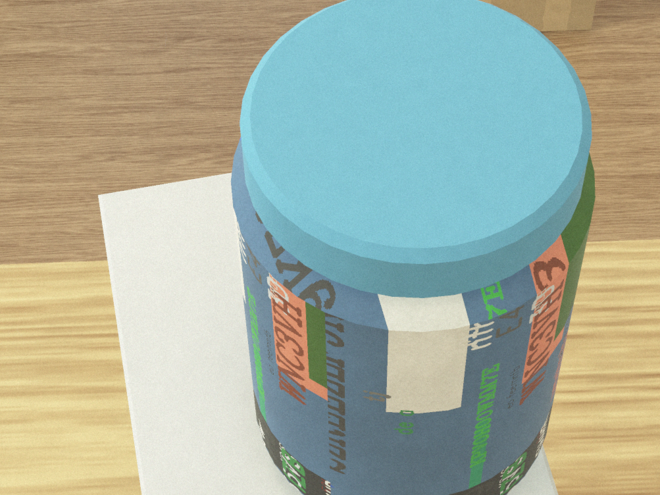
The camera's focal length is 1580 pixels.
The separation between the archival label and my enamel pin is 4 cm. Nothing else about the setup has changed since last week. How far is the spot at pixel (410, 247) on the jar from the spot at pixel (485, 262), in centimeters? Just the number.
1.4
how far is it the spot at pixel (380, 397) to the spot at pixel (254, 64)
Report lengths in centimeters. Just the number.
151.4
